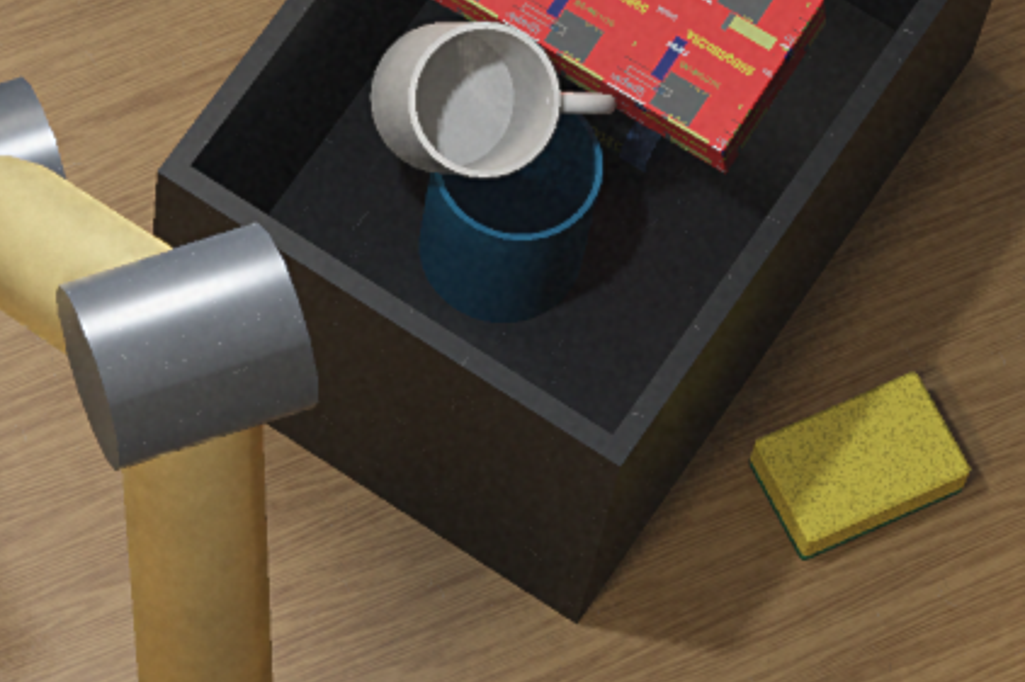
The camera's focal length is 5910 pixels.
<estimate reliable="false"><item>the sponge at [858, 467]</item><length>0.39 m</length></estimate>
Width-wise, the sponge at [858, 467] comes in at 0.06 m.
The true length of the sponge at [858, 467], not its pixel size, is 0.1 m.
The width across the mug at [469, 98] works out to 0.08 m.
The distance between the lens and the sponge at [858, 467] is 2.94 m.
